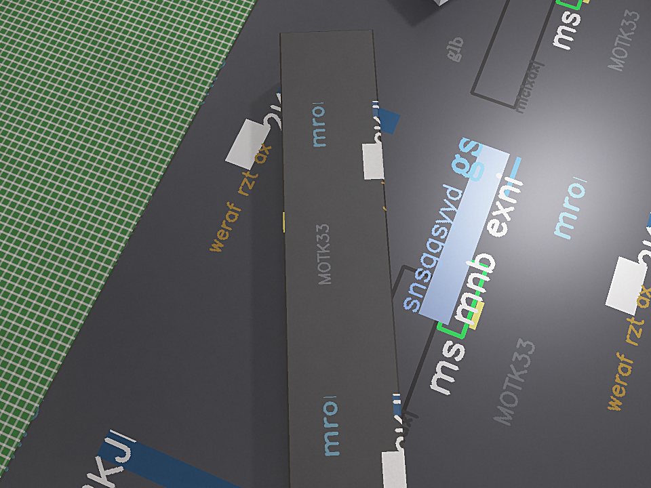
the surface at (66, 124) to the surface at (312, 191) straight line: 41.3 inches
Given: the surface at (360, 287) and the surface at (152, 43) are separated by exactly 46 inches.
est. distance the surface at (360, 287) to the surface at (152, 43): 46 inches
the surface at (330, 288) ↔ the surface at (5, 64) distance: 49.1 inches
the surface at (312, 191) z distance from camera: 12.8 inches
